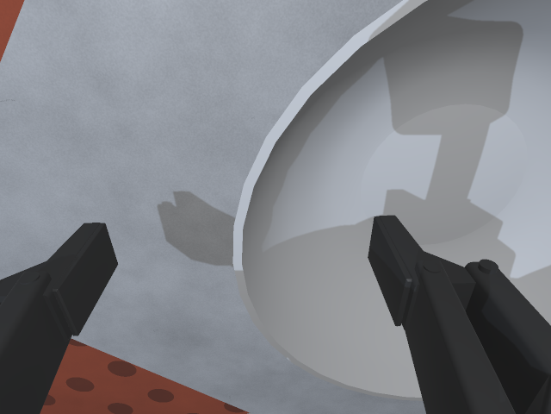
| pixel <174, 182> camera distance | 6.6 inches |
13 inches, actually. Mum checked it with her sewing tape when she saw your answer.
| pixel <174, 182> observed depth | 13 inches |
